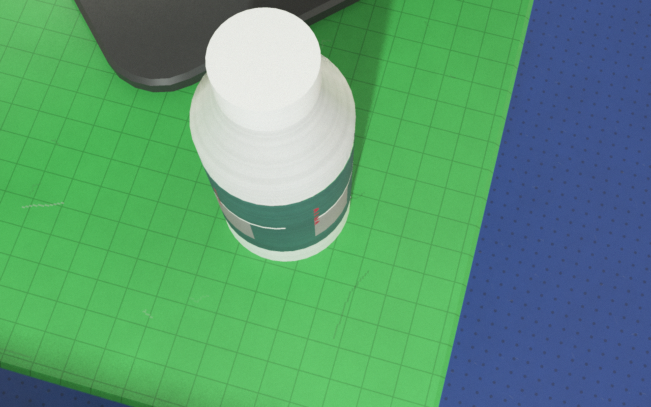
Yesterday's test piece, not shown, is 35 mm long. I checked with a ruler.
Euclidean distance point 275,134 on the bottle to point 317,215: 54 mm
